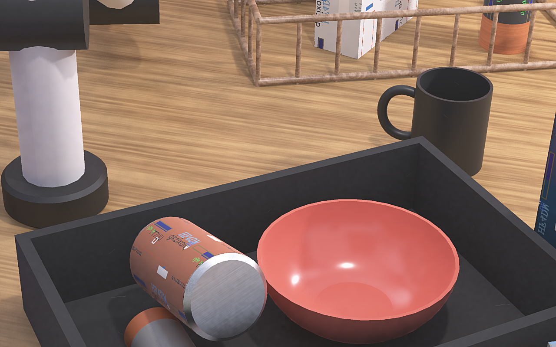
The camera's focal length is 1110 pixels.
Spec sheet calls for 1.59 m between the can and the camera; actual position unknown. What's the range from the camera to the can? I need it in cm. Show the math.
Real span ≈ 6.4 cm
Opposite edges: (173, 314), (221, 241)
Apparent span = √((221 - 173)² + (314 - 241)²) = 87 px
Depth = focal length × real span / apparent span = 1110 × 6.4 / 87 = 81.7 cm
